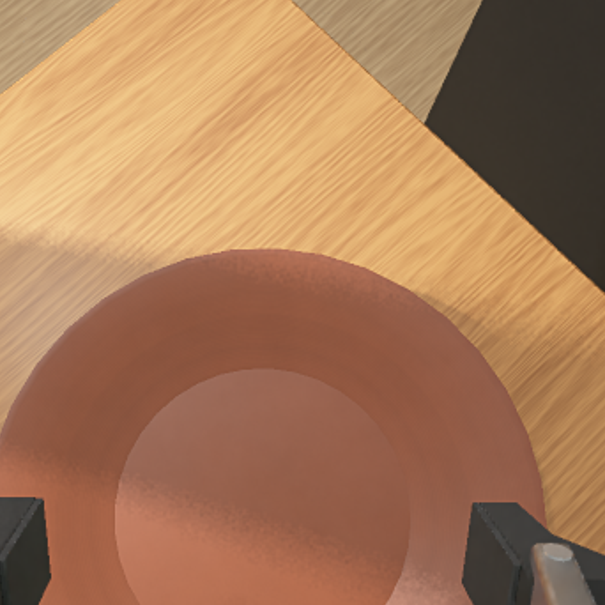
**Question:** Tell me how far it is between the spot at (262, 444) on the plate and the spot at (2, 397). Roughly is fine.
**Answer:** 10 cm

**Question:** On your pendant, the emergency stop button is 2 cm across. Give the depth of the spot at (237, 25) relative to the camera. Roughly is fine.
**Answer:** 28 cm

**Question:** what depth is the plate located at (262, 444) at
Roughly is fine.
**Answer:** 23 cm

